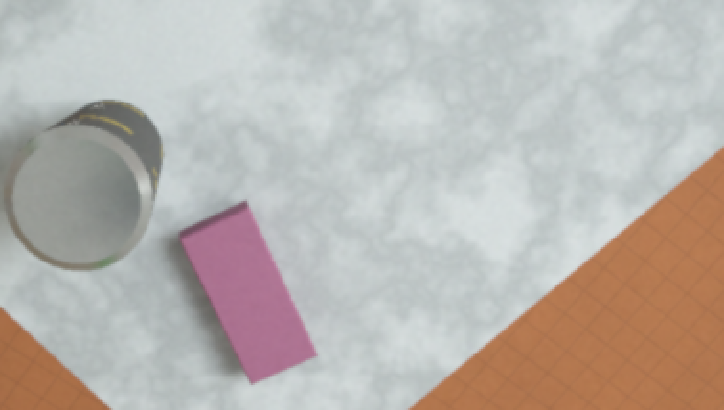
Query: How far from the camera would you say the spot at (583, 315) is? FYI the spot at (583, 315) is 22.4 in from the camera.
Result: Depth: 22.4 in.
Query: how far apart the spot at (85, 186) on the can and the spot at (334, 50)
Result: Straight line: 8.4 in.
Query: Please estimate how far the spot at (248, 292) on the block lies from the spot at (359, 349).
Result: Straight line: 3.6 in.
